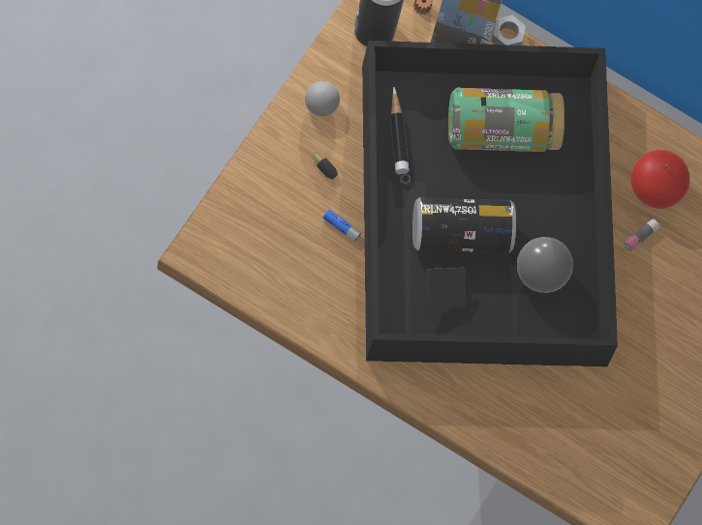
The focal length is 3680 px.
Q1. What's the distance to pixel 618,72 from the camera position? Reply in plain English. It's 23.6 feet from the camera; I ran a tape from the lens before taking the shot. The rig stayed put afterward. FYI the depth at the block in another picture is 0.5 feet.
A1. Seen from the camera, pixel 618,72 lies at a depth of 23.6 feet.

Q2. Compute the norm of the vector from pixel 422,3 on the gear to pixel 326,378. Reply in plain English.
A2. The direct distance between pixel 422,3 on the gear and pixel 326,378 works out to 3.1 feet.

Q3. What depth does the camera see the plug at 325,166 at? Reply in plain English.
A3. The camera is separated from the plug at 325,166 by 20 feet.

